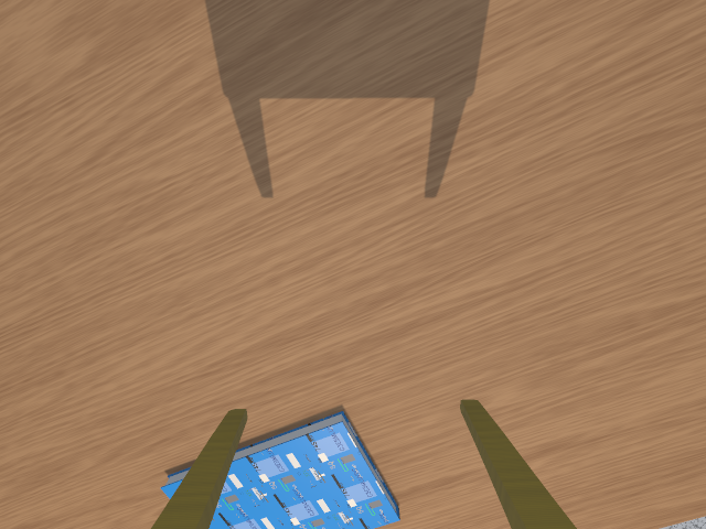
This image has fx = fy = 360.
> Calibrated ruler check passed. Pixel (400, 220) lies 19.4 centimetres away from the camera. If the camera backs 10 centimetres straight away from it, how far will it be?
29.4 centimetres
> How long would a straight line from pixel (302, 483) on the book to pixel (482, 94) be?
26.1 centimetres
